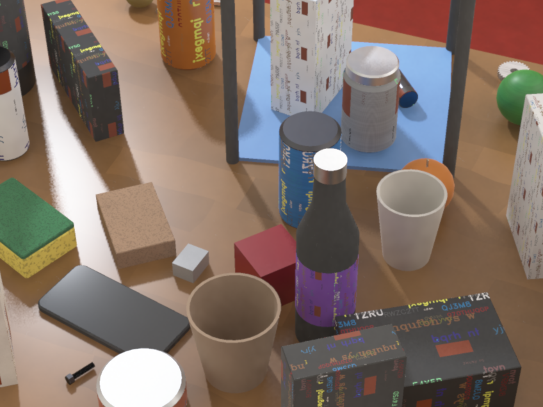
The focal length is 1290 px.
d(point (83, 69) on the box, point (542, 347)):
601 mm
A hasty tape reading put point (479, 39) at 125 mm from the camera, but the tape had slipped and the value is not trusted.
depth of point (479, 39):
3253 mm
